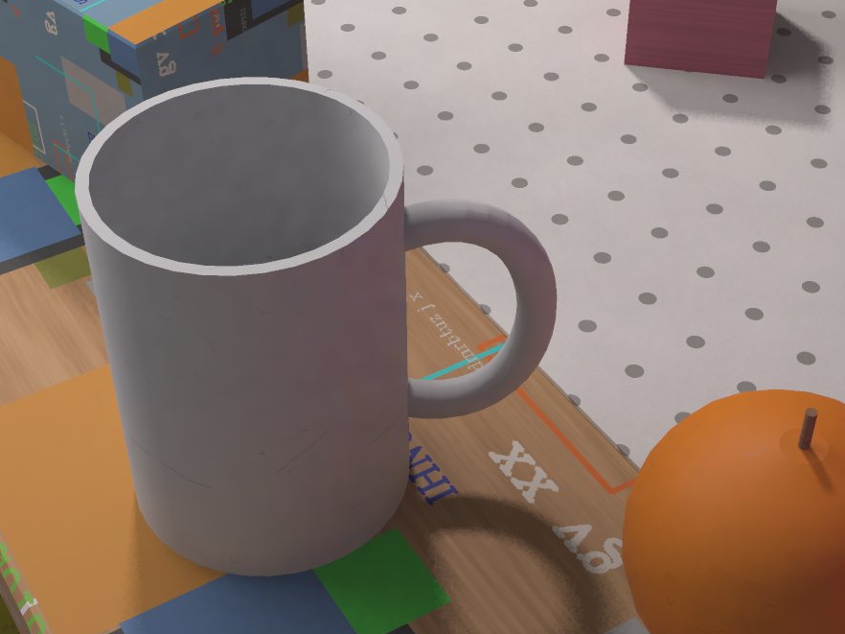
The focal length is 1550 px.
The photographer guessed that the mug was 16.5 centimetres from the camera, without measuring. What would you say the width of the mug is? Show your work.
Distance ≈ 35.9 cm
Edge pixels: (108, 355), (551, 266)
Size in pixels = √((551 − 108)² + (355 − 266)²) = 452 px
Real size = distance × size in pixels / focal length = 35.9 × 452 / 1550 = 10.5 cm
